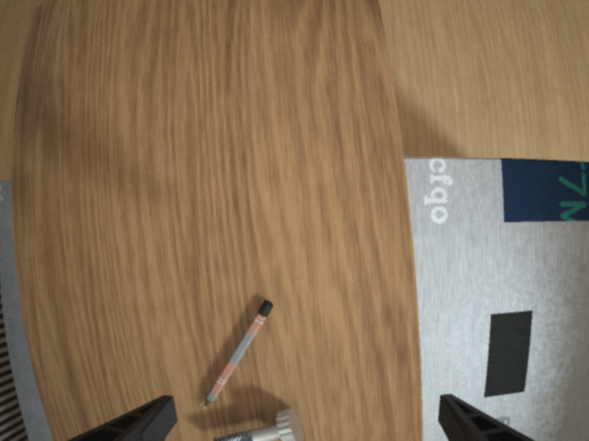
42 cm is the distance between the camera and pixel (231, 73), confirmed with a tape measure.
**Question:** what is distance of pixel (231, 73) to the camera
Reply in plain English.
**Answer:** The camera is separated from pixel (231, 73) by 42 cm.

